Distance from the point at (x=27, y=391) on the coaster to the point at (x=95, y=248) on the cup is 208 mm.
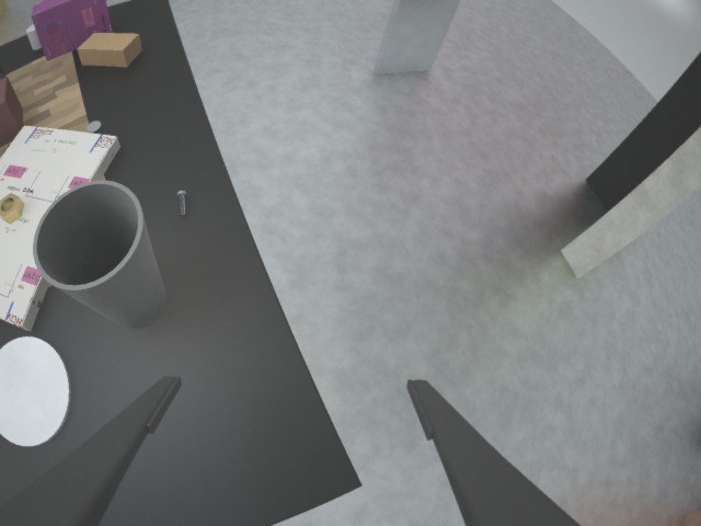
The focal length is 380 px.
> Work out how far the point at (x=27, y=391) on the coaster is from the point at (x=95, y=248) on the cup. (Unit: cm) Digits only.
20.8
